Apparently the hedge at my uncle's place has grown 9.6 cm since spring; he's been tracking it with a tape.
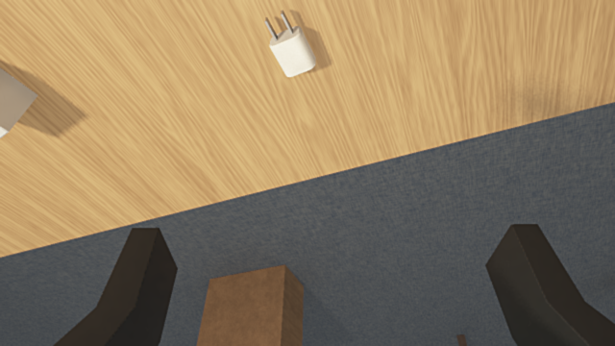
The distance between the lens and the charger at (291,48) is 28.4 cm.
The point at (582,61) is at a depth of 31 cm.
